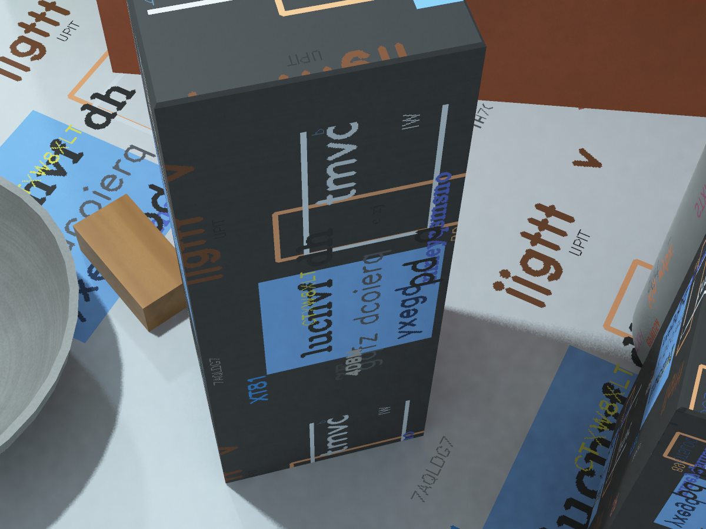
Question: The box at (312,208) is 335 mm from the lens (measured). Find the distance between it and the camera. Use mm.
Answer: 335 mm

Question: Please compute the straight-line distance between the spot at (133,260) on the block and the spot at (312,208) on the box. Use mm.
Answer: approx. 202 mm

